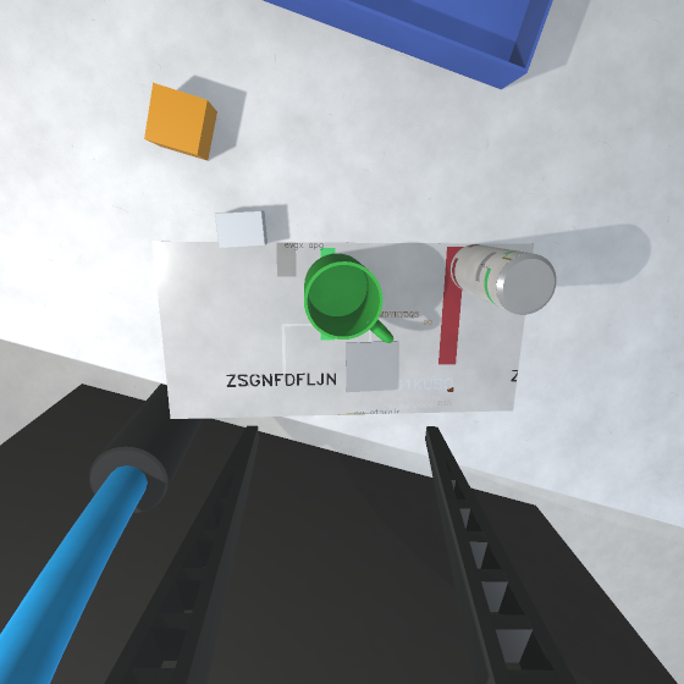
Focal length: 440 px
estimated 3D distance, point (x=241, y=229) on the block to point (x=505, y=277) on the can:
25 centimetres
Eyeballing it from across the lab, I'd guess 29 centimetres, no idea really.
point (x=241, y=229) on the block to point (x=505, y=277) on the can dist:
25 centimetres
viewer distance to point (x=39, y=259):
47 centimetres
